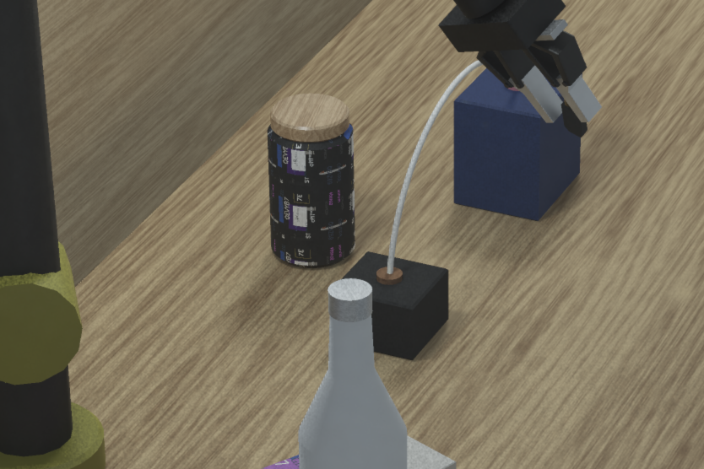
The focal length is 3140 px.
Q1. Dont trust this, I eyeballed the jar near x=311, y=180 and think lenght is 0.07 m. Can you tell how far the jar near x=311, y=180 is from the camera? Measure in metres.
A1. approx. 2.71 m

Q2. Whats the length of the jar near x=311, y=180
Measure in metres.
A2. approx. 0.15 m

